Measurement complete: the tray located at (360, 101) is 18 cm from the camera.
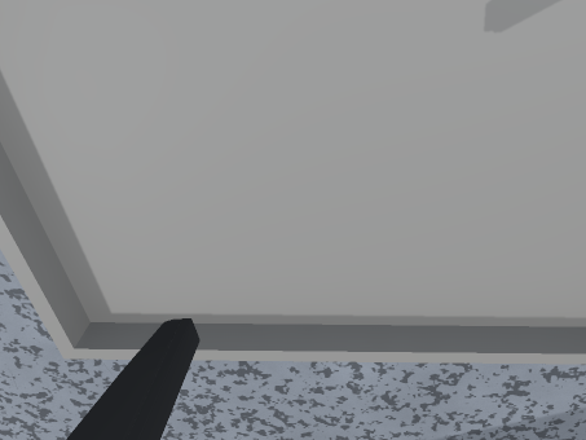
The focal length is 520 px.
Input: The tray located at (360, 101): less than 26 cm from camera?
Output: yes
